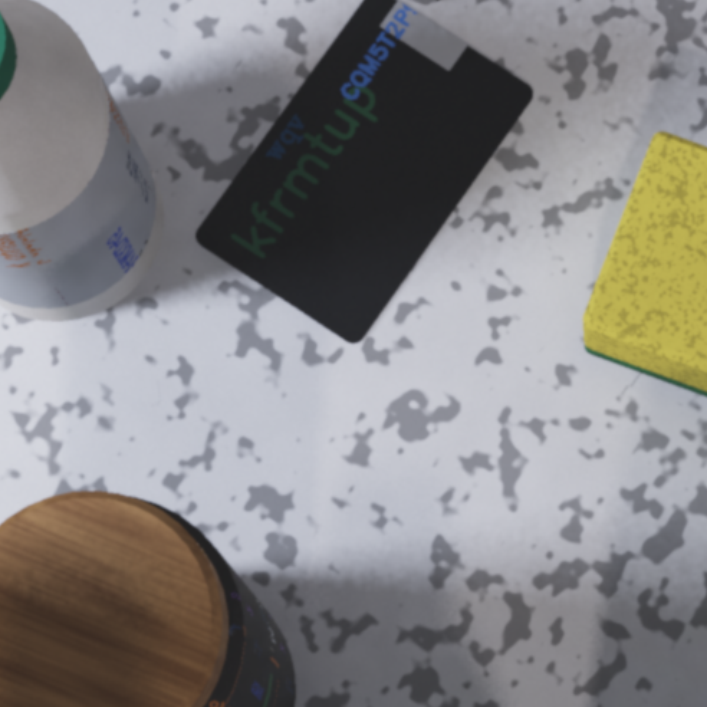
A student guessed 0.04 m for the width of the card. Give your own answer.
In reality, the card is 0.054 m wide.
